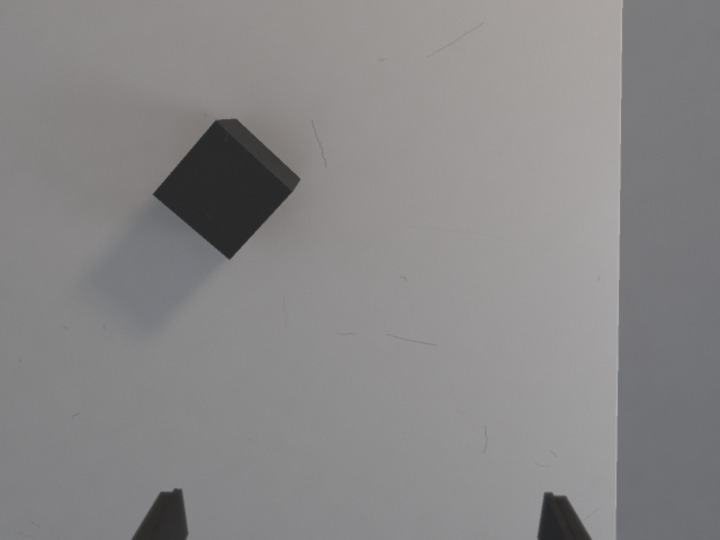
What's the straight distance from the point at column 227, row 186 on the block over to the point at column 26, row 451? 26.8cm.
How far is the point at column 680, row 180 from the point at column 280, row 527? 130cm.
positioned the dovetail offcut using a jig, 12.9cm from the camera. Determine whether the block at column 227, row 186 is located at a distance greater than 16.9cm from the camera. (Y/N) Y.
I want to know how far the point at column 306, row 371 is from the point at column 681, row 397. 148.6cm.
